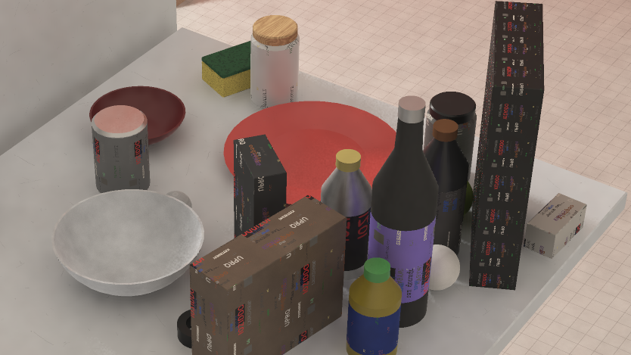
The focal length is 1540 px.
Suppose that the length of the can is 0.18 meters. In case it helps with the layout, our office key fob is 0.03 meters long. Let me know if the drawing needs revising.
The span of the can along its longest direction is 0.18 meters.
